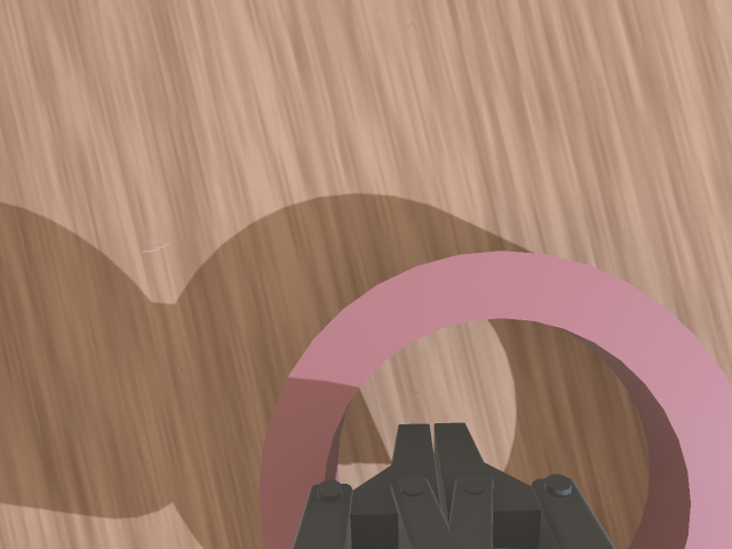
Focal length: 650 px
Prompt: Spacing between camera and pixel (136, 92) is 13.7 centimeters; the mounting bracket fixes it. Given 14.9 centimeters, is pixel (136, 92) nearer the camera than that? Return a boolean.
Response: True

